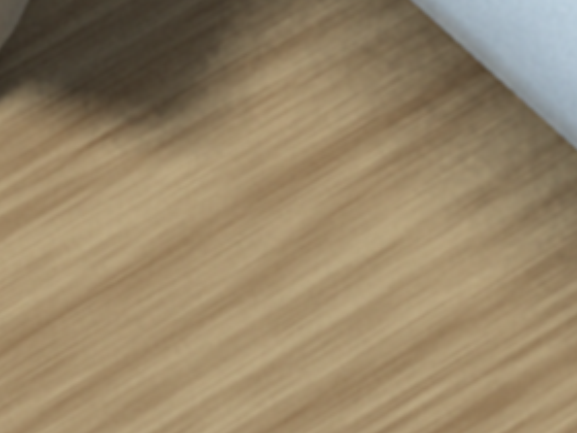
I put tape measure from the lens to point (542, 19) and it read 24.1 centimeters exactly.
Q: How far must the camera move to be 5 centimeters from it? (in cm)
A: 19.1 centimeters
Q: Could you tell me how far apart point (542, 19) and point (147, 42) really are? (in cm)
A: around 31.8 centimeters
